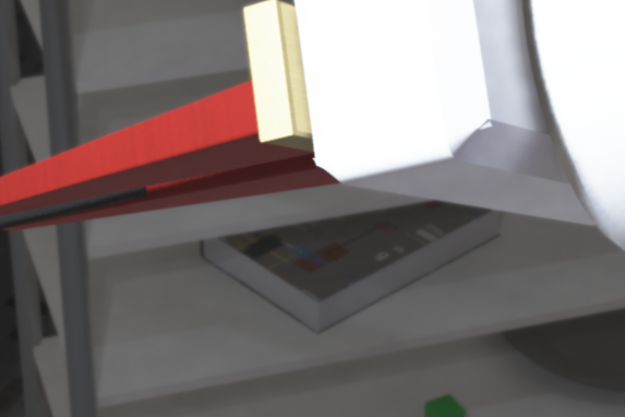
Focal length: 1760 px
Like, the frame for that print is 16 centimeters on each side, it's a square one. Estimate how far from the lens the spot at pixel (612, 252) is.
148.6 centimeters from the camera.
